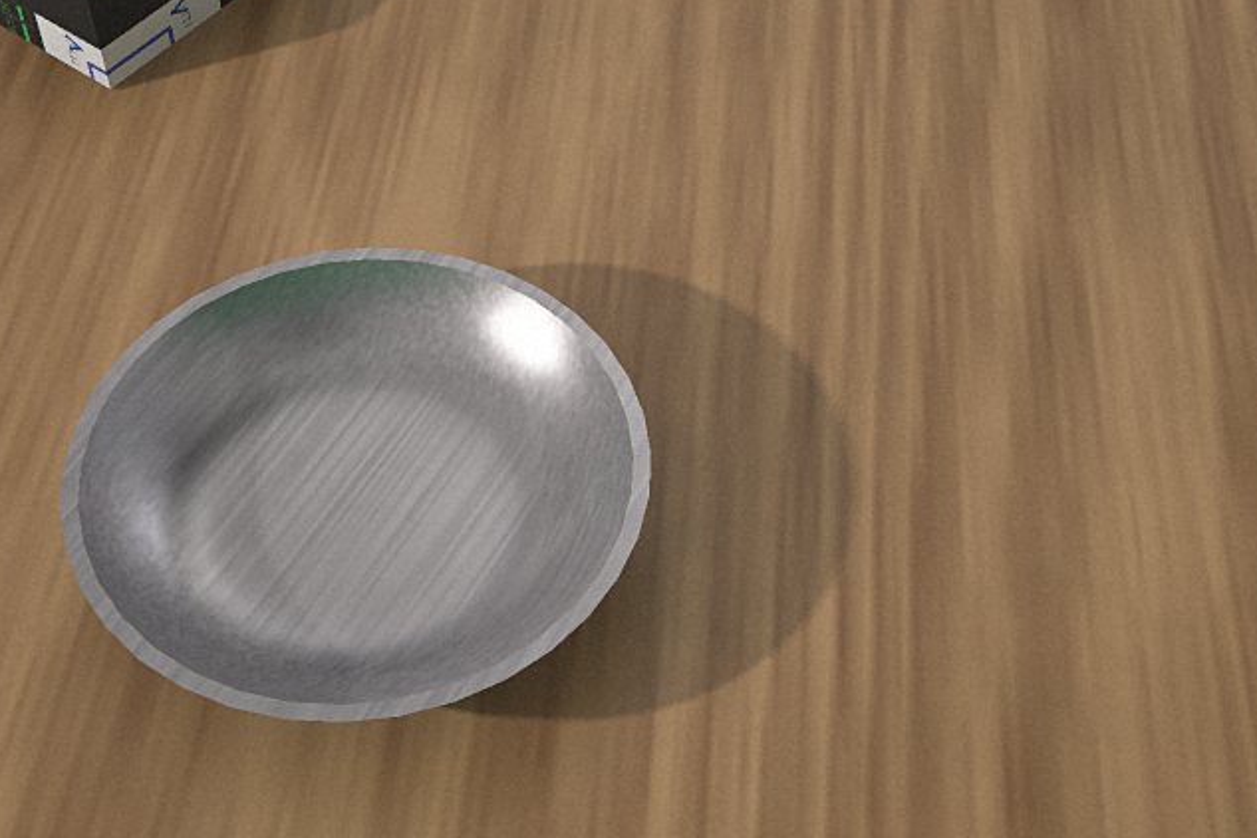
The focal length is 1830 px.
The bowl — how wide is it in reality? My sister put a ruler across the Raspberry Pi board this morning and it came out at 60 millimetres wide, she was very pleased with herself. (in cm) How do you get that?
Distance ≈ 30.8 cm
Endpoints: (66, 542), (645, 427)
Size in pixels = sqrt((645 - 66)^2 + (542 - 427)^2) = 590 px
Real size = distance * size in pixels / focal length = 30.8 * 590 / 1830 = 9.9 cm
